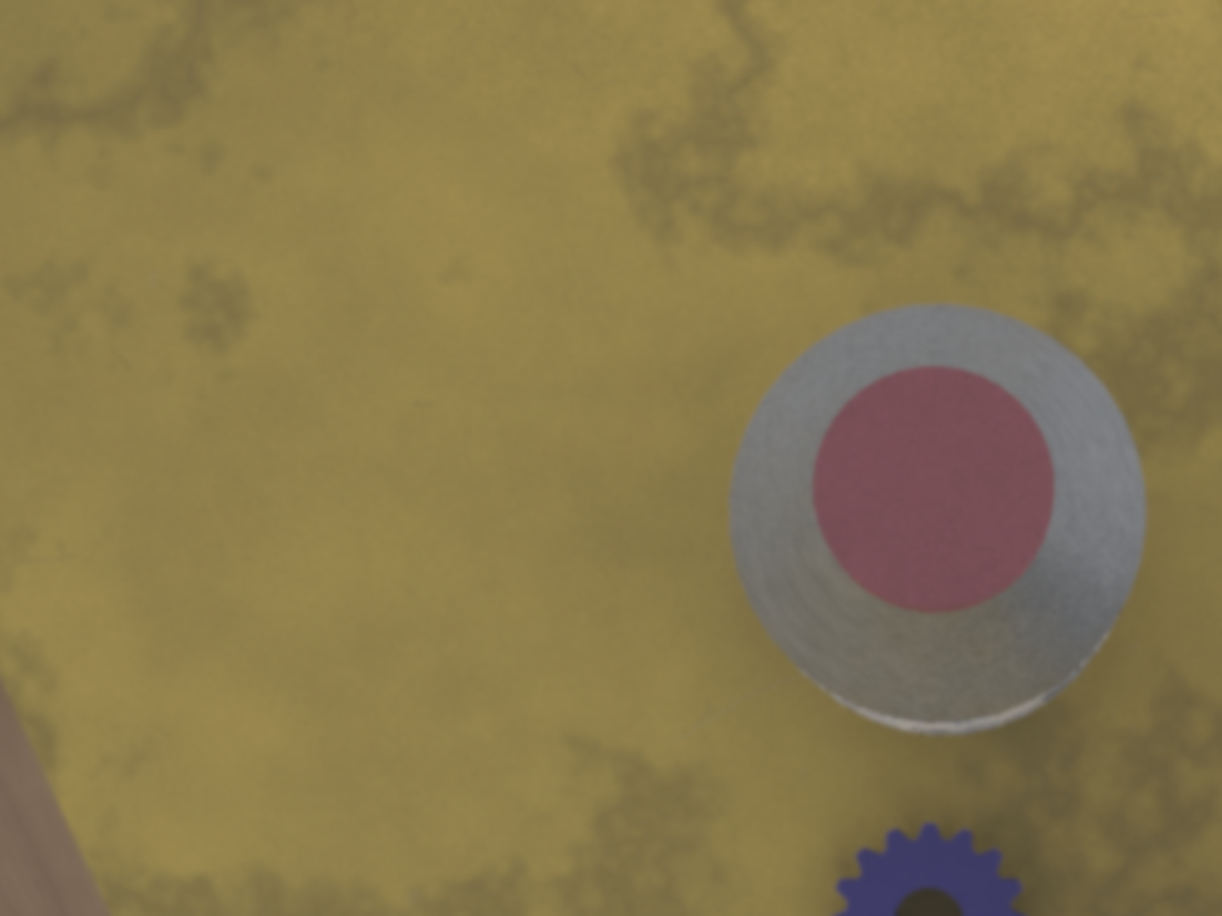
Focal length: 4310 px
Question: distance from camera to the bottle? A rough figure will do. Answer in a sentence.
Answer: The bottle sits about 53 centimetres away.

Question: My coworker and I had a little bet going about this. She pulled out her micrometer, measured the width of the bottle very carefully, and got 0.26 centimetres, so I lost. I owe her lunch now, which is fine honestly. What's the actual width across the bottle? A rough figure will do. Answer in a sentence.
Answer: 0.26 centimetres can't be right. It looks like about 5 centimetres.

